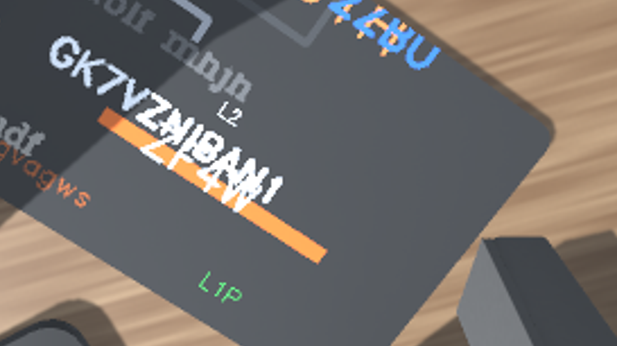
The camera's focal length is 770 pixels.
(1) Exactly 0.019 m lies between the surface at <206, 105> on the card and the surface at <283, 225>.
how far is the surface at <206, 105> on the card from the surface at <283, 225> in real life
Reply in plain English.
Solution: 0.019 m, going by the figure you gave.
